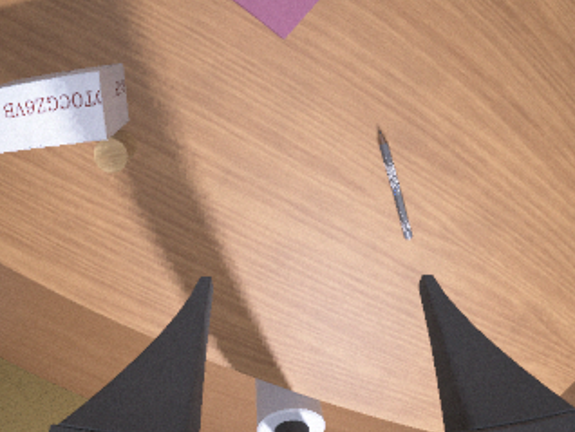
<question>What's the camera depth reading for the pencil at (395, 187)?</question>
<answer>39.4 centimetres</answer>
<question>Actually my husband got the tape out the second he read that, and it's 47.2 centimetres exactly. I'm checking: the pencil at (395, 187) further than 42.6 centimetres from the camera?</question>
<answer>yes</answer>
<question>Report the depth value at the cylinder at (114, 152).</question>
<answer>39.8 centimetres</answer>
